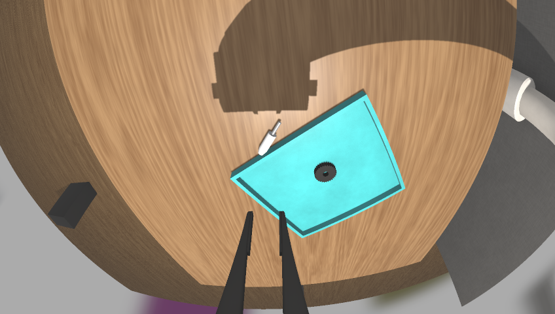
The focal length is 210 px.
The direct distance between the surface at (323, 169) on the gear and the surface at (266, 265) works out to 316 millimetres.
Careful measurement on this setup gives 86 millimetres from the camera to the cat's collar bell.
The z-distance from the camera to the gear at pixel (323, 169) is 271 millimetres.
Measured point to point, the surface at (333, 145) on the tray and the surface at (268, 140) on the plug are 82 millimetres apart.
